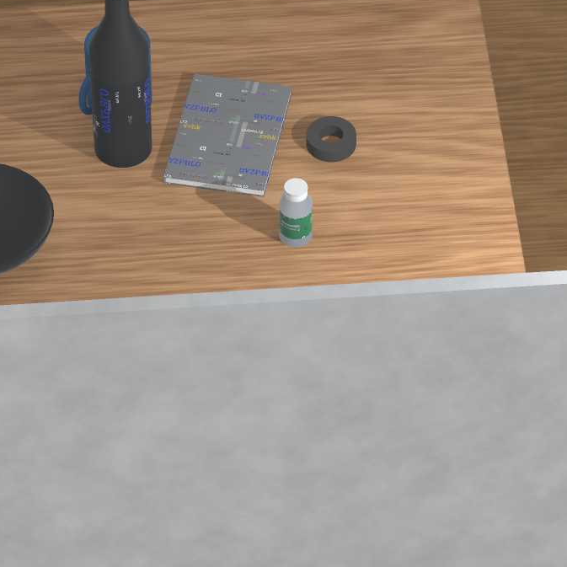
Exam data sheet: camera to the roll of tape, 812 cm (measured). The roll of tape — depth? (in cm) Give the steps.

Depth = 812.0 cm (your figure)
So the depth is 812.0 cm.
